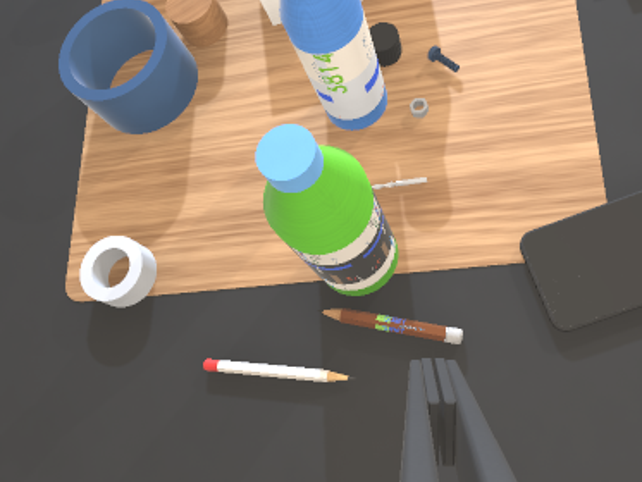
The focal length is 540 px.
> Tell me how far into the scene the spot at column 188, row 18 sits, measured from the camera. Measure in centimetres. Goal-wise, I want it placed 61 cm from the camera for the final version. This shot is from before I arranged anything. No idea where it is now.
49
